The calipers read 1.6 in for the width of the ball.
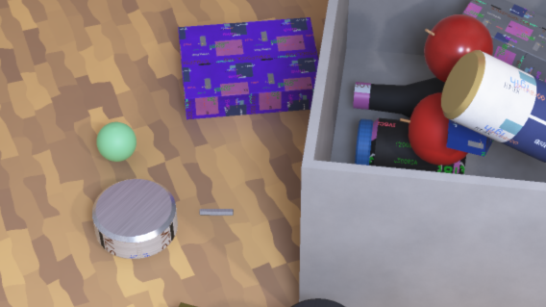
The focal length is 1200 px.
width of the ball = 1.6 in
